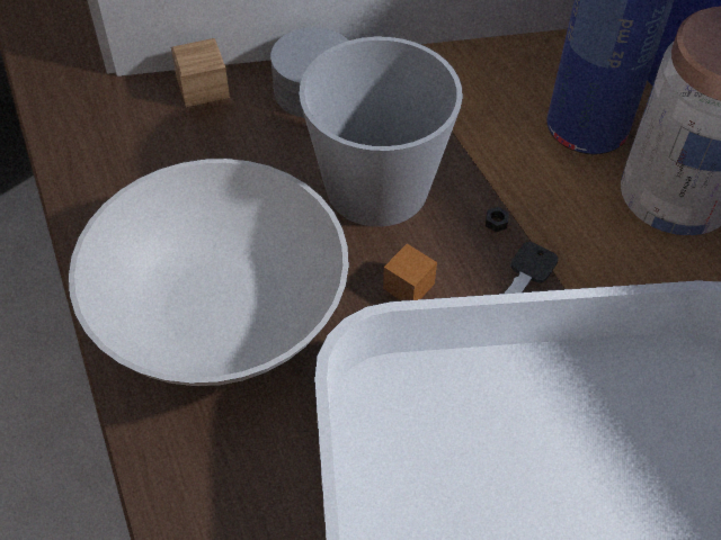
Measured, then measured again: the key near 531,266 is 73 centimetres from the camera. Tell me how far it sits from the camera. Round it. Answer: 73 centimetres.
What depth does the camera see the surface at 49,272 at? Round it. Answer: 204 centimetres.
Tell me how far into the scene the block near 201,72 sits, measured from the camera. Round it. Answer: 81 centimetres.
